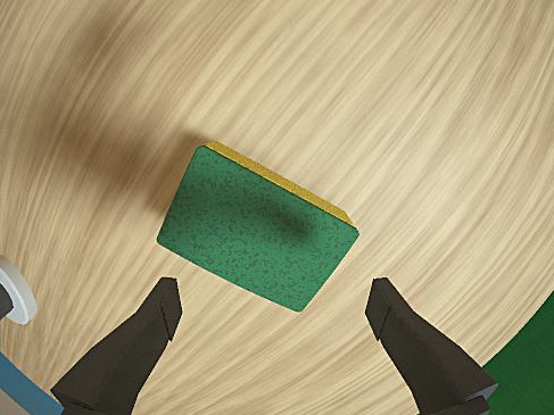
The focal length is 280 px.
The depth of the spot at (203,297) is 201 mm.
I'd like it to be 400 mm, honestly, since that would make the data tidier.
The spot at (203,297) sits 201 mm from the camera.
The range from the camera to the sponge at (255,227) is 144 mm.
